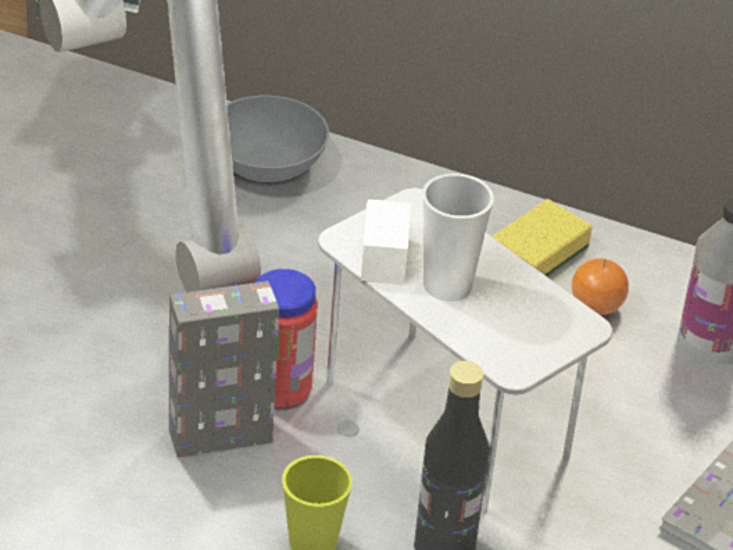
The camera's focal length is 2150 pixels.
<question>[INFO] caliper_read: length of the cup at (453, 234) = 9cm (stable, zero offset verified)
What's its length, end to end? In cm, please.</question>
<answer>9cm</answer>
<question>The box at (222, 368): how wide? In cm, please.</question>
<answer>8cm</answer>
